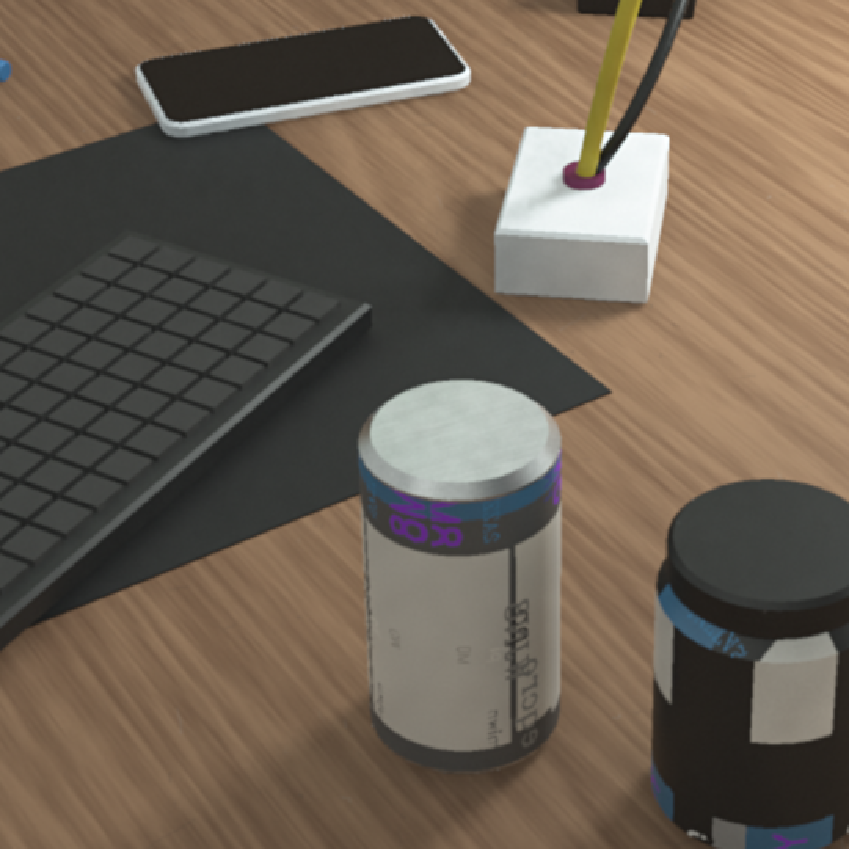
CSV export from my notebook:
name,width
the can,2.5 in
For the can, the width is 2.5 in.
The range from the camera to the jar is 32.1 in.
